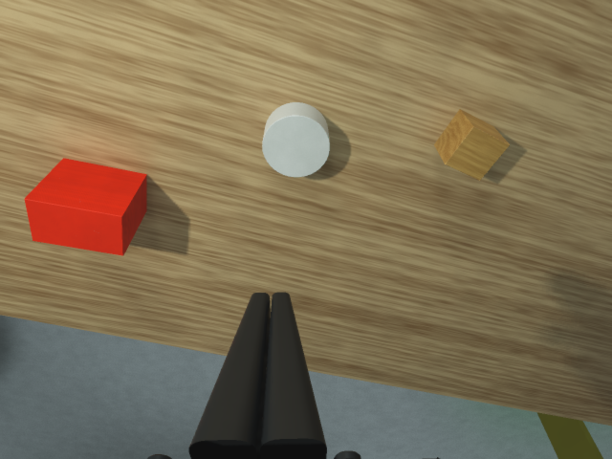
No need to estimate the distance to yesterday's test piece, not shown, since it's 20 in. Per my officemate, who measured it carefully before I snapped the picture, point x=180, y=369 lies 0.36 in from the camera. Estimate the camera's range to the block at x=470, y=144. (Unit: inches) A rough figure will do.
13 in
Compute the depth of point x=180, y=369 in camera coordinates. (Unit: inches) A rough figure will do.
That 0.36 in doesn't fit this picture. I'd estimate 80 in.
